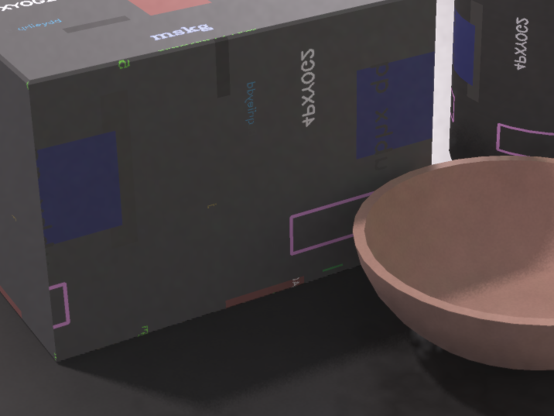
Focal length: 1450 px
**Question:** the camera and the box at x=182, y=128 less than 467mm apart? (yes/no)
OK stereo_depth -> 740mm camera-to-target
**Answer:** no

